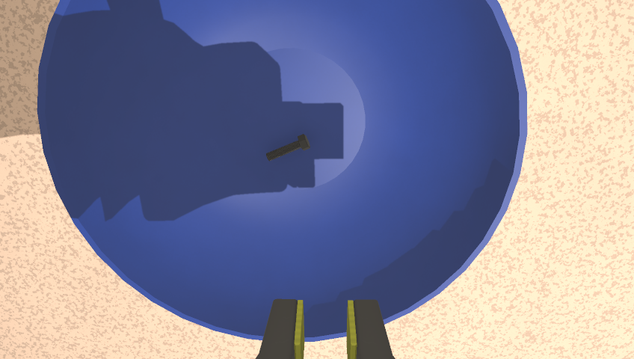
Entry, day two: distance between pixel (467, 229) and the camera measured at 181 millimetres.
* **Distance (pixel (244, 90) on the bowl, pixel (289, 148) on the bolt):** 38 millimetres
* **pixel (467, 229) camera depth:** 181 millimetres
